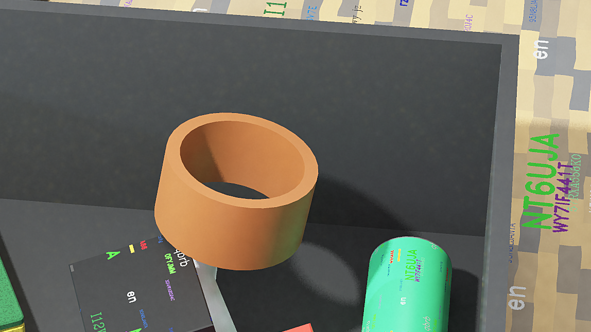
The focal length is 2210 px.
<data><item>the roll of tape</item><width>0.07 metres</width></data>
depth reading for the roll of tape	1 metre
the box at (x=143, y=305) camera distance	1 metre
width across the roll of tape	0.07 metres
